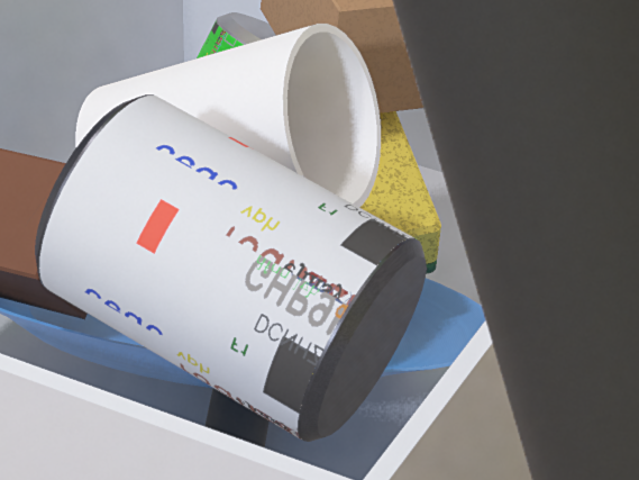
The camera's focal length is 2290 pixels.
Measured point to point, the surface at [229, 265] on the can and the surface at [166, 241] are 22 mm apart.
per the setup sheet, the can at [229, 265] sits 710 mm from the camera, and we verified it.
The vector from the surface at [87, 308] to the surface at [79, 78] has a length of 301 mm.
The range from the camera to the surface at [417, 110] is 1068 mm.
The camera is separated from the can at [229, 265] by 710 mm.
